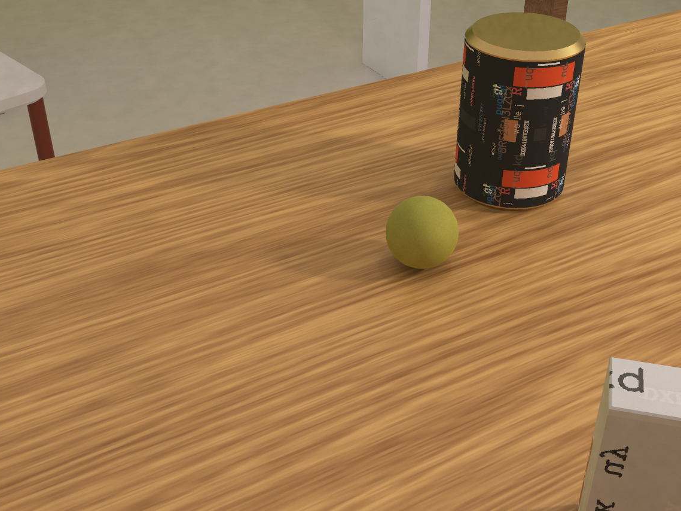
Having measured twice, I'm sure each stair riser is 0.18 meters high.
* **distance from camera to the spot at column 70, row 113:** 2.47 meters.
